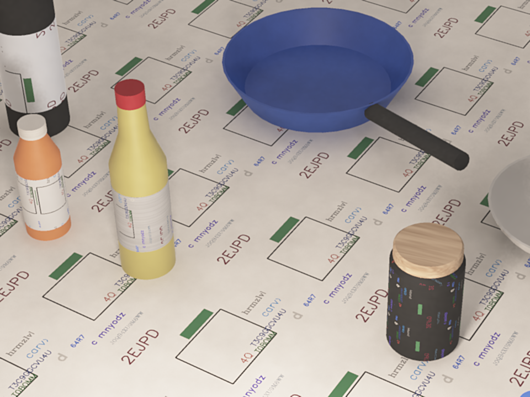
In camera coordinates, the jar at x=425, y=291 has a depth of 1.29 meters.
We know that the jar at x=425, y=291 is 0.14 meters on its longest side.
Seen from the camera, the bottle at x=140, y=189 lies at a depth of 1.39 meters.
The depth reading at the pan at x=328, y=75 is 1.75 meters.
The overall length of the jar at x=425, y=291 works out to 0.14 meters.
